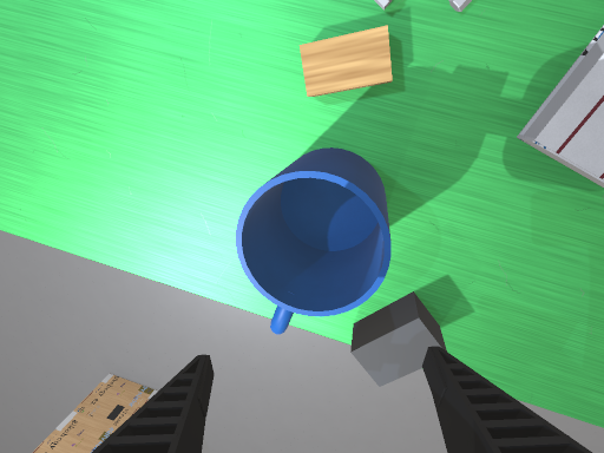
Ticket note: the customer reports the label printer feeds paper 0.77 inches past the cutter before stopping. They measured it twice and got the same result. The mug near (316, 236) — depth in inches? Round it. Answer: Roughly 9 inches
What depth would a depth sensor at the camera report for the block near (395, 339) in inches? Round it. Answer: Roughly 9 inches
